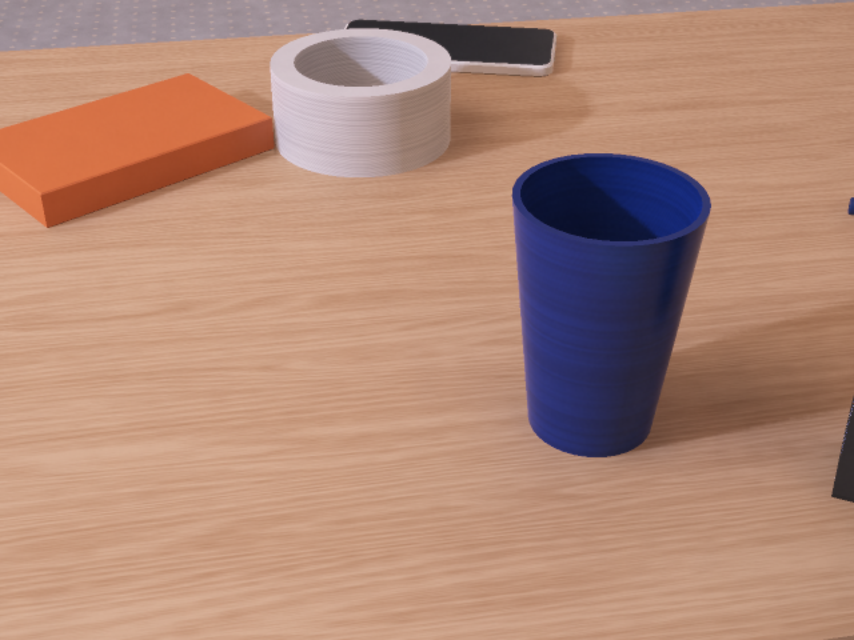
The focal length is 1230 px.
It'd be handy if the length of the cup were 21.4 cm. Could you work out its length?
roughly 11.7 cm
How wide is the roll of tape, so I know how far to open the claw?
roughly 9.9 cm
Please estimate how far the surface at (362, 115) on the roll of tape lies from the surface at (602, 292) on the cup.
roughly 27 cm
